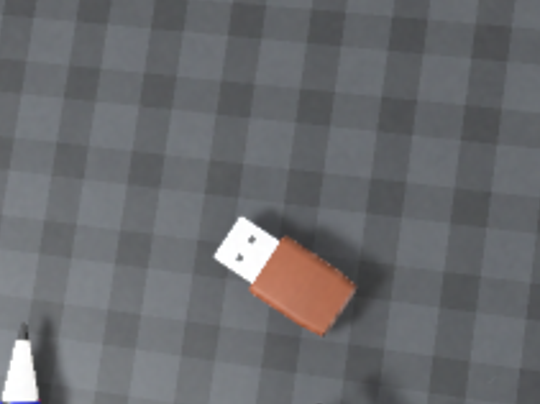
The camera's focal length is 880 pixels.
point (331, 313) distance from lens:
20.3 cm
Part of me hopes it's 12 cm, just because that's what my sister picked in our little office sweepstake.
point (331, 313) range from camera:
20.3 cm
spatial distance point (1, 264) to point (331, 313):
8.8 cm
